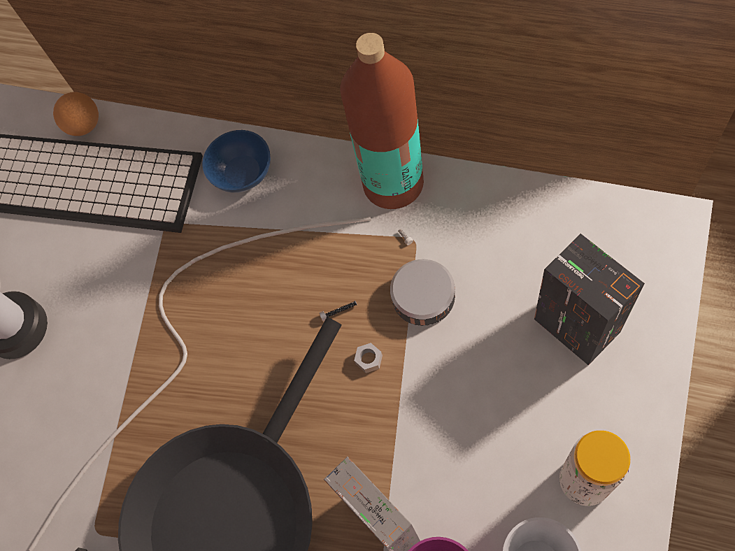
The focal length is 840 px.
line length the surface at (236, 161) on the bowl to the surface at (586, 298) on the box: 0.574 m.
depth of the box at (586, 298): 0.937 m.
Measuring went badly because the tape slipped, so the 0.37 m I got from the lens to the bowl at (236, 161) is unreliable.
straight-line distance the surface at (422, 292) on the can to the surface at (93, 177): 0.534 m.
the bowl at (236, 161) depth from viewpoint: 1.252 m.
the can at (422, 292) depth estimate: 1.103 m.
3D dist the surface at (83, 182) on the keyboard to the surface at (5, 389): 0.324 m.
